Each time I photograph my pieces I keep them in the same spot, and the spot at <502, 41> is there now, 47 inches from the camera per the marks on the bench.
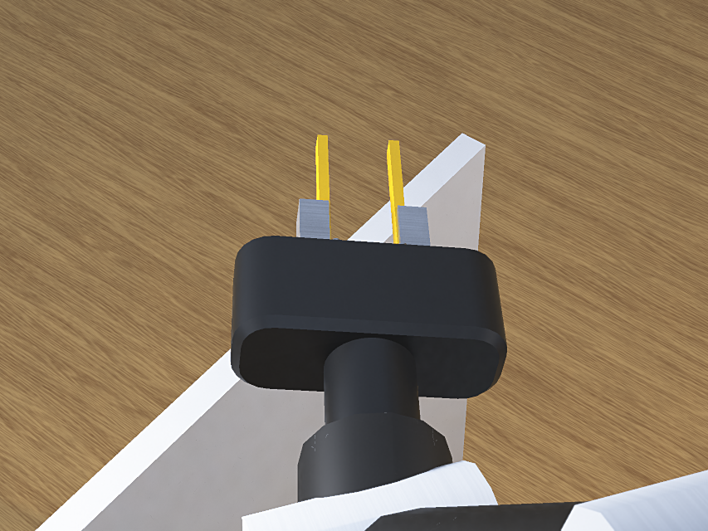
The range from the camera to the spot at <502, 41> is 47 inches.
